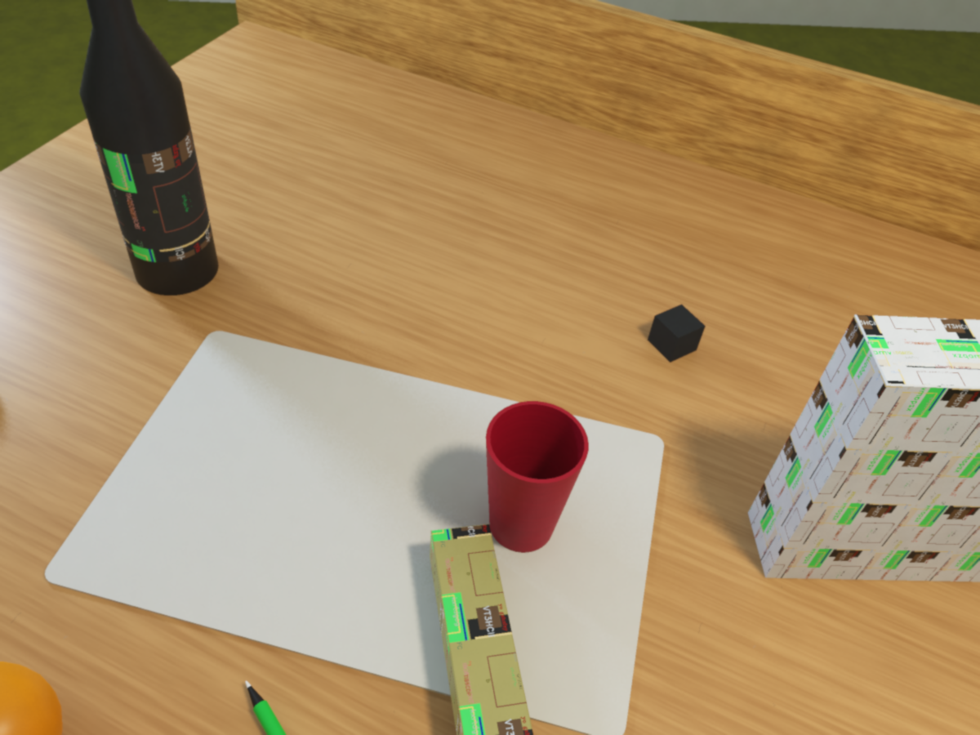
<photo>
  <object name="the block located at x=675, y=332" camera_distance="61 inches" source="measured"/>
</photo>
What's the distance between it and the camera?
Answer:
61 inches
